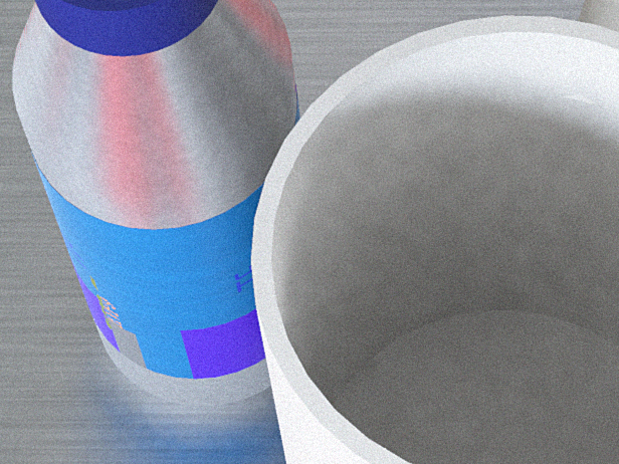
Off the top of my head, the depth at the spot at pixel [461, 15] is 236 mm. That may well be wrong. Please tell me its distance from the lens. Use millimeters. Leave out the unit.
463
